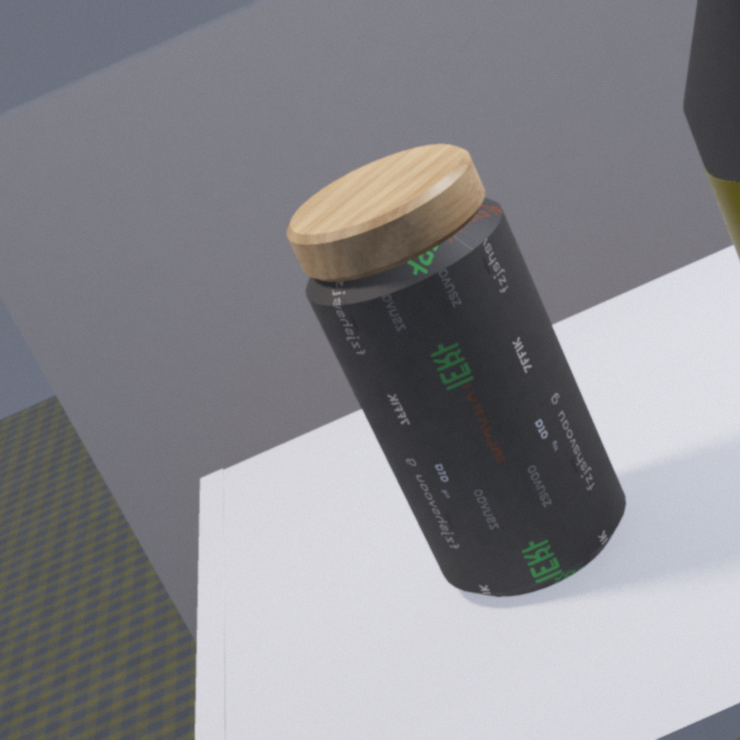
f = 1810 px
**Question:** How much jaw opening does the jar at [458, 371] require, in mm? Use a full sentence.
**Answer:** The jar at [458, 371] measures 59 millimeters across.

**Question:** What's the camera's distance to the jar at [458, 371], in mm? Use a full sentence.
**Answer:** The jar at [458, 371] sits 499 millimeters from the camera.

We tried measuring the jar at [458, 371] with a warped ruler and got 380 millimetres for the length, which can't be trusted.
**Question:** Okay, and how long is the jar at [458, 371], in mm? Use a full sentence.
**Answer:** The true length of the jar at [458, 371], not its pixel size, is 133 millimeters.

